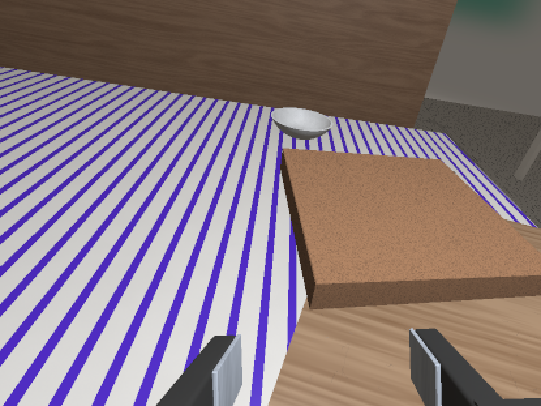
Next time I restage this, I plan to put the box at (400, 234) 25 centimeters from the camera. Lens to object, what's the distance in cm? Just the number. 26.9
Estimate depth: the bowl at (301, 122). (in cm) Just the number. 53.6
